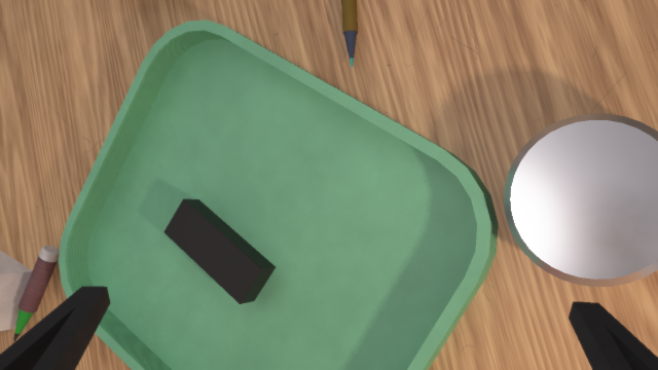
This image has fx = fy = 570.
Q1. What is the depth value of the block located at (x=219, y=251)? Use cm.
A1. Approximately 38.4 cm.

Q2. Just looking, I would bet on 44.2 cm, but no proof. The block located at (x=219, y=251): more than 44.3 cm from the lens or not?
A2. no

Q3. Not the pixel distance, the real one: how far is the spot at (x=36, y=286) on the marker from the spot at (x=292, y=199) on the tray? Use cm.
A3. I'd say 24.2 cm.

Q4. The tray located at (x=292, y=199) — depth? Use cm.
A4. The tray located at (x=292, y=199) sits about 38.4 cm away.

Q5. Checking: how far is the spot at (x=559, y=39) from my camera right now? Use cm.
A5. It's about 32.1 cm away.

